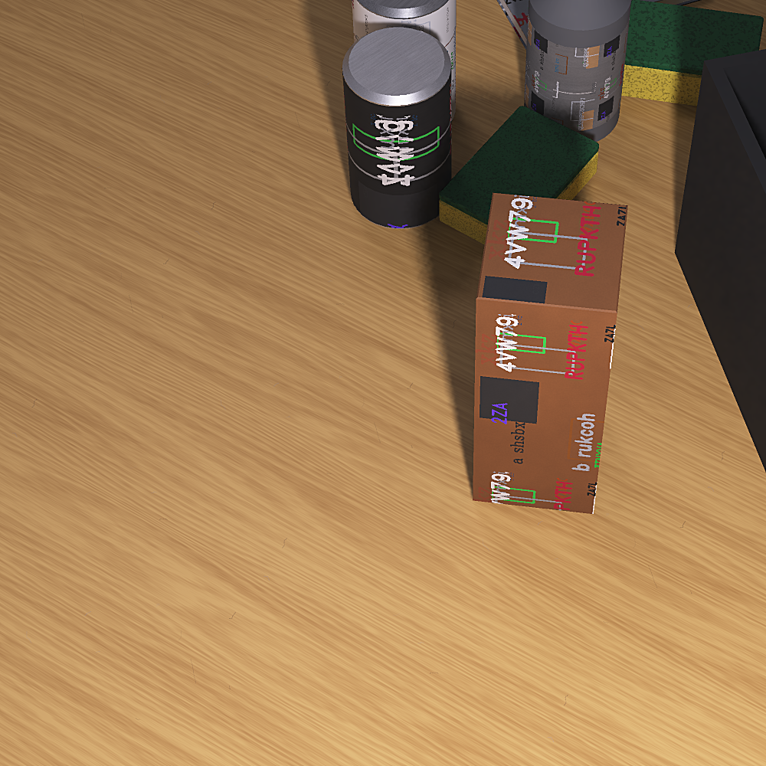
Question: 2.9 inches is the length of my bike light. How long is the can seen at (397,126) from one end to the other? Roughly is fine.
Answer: approximately 5 inches

